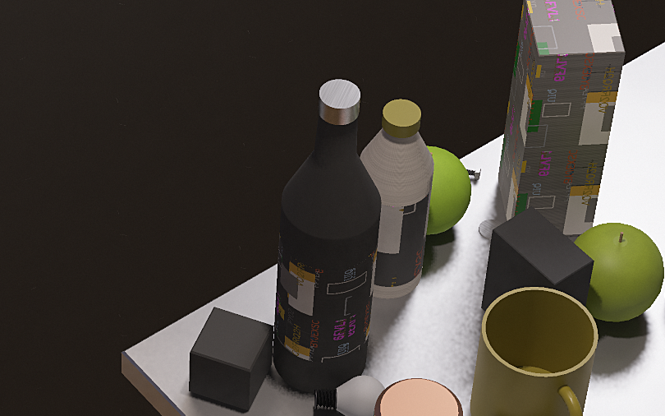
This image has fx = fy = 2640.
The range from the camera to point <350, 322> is 2.1 m.
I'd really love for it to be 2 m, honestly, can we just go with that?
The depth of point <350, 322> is 2.1 m.
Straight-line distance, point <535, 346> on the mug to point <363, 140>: 0.8 m.
